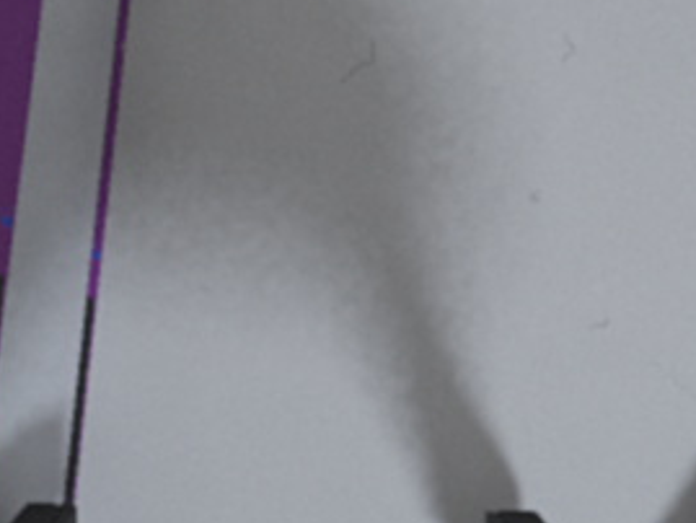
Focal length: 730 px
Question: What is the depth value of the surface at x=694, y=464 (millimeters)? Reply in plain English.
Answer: The surface at x=694, y=464 has a depth from the camera of 120 mm.

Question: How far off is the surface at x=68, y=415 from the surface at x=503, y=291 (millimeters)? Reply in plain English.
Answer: The distance from the surface at x=503, y=291 to the surface at x=68, y=415 is 80 mm.

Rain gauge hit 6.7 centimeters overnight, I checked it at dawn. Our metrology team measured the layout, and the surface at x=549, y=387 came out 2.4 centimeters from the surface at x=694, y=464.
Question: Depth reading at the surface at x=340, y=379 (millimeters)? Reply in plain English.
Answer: The camera sees the surface at x=340, y=379 at a depth of 128 mm.

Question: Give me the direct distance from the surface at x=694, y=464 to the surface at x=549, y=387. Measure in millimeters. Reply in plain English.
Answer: Measured point to point, the surface at x=694, y=464 and the surface at x=549, y=387 are 24 mm apart.

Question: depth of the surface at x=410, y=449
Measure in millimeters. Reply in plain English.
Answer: The z-distance from the camera to the surface at x=410, y=449 is 125 mm.

